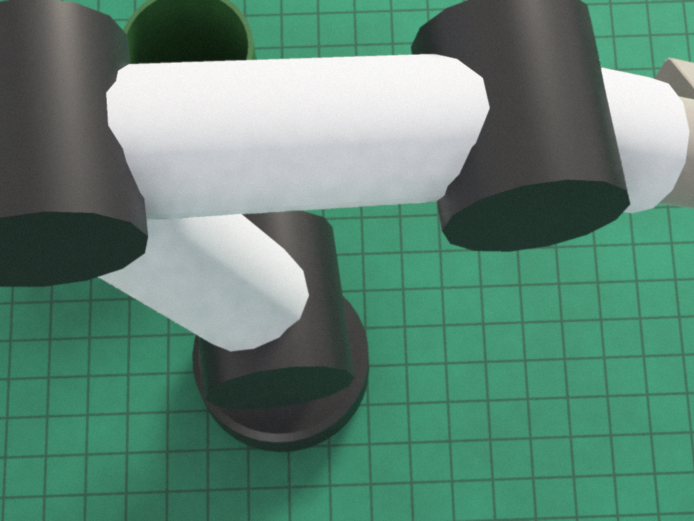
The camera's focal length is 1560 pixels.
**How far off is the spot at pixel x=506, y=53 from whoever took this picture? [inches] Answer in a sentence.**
The camera is separated from the spot at pixel x=506, y=53 by 24.7 inches.

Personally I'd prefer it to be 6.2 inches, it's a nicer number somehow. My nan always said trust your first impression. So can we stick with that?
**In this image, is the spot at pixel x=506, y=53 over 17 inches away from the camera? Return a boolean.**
true

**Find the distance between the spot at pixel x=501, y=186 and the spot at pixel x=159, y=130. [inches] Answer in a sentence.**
The 3D distance between the spot at pixel x=501, y=186 and the spot at pixel x=159, y=130 comes to 5.3 inches.

